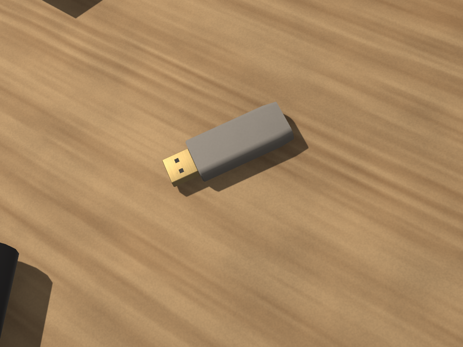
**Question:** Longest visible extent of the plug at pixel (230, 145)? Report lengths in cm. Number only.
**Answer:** 5.3

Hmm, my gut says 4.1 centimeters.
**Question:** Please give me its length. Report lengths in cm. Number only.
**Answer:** 5.3

